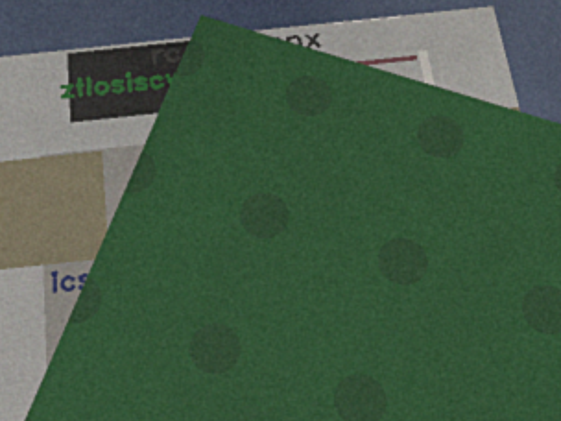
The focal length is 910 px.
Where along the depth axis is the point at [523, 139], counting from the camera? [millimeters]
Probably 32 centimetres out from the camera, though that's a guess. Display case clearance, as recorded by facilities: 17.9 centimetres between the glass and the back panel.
Looks like 299 mm.
